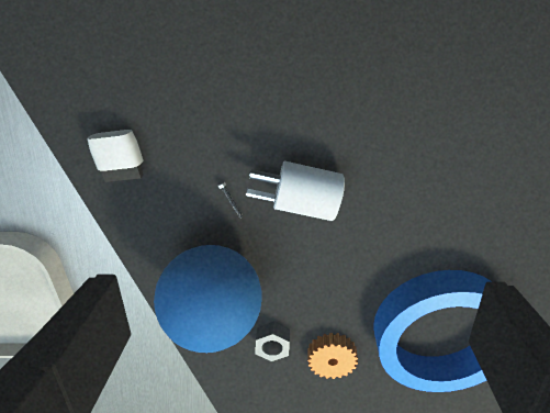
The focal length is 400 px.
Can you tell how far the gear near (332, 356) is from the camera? 30.5 centimetres.
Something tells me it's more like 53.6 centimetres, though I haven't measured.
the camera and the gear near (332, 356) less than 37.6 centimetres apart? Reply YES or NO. YES.
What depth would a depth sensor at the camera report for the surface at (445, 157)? 23.7 centimetres.
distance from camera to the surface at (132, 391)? 35.7 centimetres.
